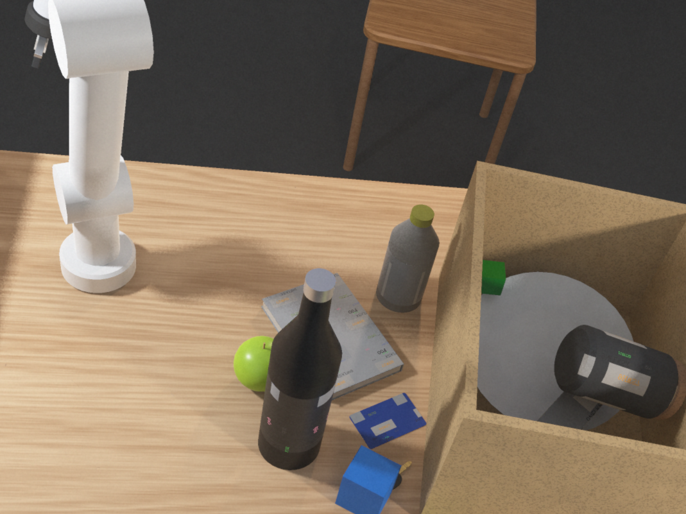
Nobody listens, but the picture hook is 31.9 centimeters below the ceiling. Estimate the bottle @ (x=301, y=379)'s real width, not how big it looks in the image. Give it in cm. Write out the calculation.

Depth ≈ 97.7 cm
Opposite edges: (269, 361), (337, 377)
Size in pixels = sqrt((337 - 269)^2 + (377 - 361)^2) = 70 px
Focal length ≈ 920 px
Actual size = depth * size in pixels / focal length = 97.7 * 70 / 920 = 7.4 cm
